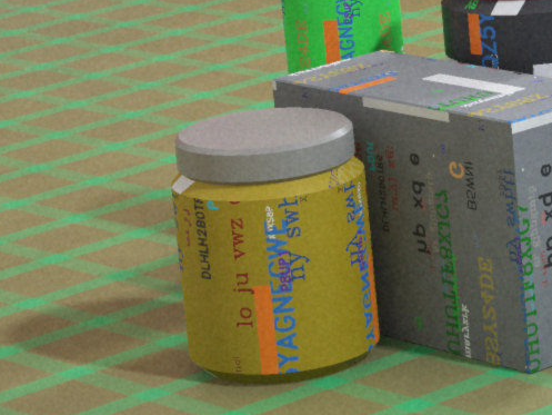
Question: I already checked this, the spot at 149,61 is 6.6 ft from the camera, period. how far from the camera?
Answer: Based on your figure, 6.6 ft.

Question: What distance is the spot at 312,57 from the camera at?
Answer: It's 4.9 ft away.

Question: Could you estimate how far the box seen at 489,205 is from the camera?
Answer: The depth is 4.4 ft.

